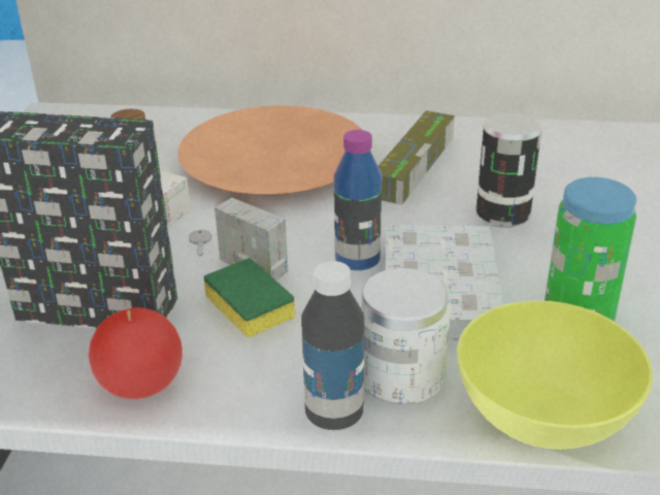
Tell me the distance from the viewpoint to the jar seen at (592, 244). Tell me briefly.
The jar seen at (592, 244) is at a depth of 81.2 centimetres.
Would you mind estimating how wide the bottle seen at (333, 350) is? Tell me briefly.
The physical width of the bottle seen at (333, 350) comes out to 5.1 centimetres.
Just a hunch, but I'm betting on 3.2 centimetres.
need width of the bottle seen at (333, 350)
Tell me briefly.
The width of the bottle seen at (333, 350) is 5.1 centimetres.
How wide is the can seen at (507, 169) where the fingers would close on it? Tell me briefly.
For the can seen at (507, 169), the width is 6.3 centimetres.
